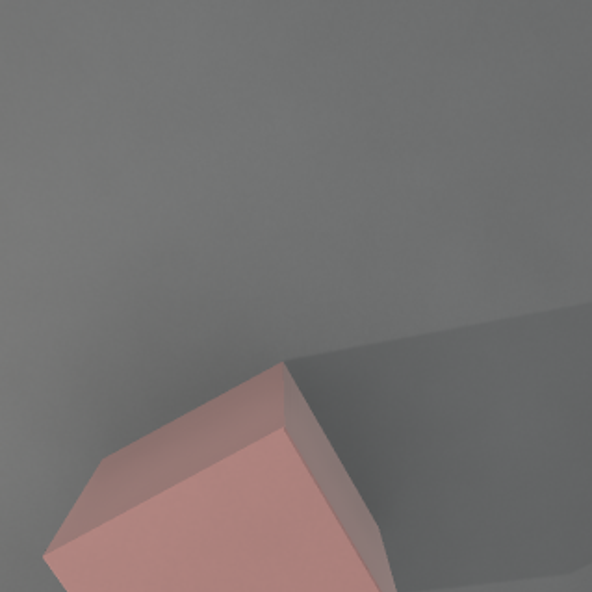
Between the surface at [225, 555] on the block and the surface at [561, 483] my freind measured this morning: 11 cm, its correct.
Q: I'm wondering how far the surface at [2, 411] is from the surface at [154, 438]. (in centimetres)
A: 4.3 cm.
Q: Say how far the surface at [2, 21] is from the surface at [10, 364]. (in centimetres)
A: 8.6 cm.
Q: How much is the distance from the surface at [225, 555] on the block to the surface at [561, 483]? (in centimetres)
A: 11 cm.
